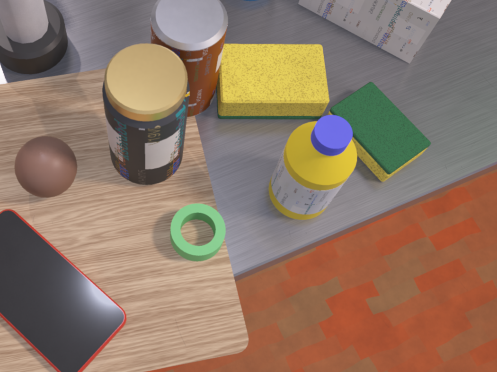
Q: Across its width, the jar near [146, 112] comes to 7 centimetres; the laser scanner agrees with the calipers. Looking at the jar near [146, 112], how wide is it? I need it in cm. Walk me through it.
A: Real size = 7.0 cm (your figure)
So the width is 7.0 cm.
